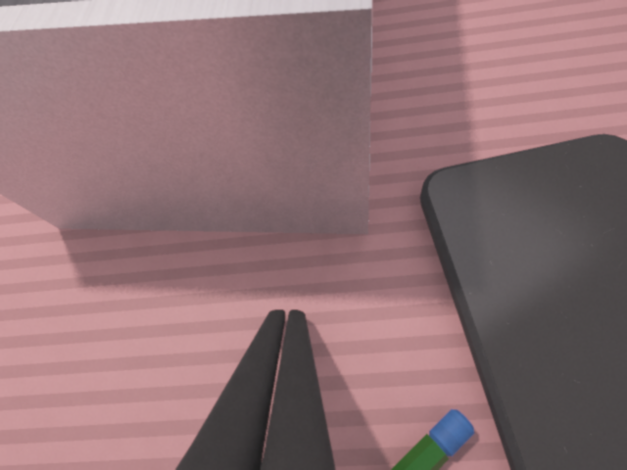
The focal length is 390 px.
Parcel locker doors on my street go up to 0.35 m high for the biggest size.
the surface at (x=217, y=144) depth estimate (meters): 0.098
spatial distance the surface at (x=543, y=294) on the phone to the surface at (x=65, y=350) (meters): 0.159
